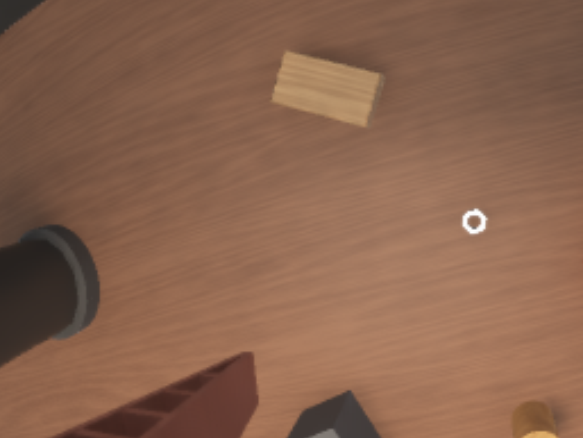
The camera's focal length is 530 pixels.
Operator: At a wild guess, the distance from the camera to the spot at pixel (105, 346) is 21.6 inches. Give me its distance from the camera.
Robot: Depth: 15.9 inches.
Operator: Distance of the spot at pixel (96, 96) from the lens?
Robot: That's 14.7 inches.
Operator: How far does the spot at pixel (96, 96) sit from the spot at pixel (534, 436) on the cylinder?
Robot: About 14.9 inches, straight-line.
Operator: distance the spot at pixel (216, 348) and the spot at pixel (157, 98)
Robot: About 7 inches.
